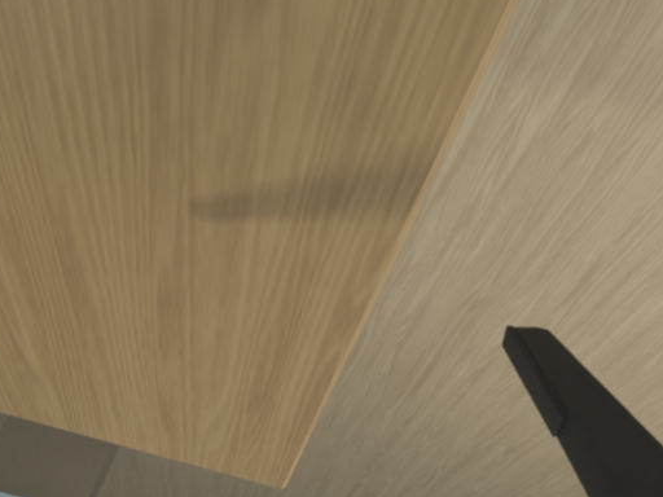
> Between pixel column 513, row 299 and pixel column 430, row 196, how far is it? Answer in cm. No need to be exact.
39 cm.
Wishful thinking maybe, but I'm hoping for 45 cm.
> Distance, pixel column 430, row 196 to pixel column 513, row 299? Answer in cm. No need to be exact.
39 cm.
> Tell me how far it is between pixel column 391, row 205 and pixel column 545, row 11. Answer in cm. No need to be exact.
89 cm.
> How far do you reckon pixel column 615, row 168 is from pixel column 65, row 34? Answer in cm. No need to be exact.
112 cm.
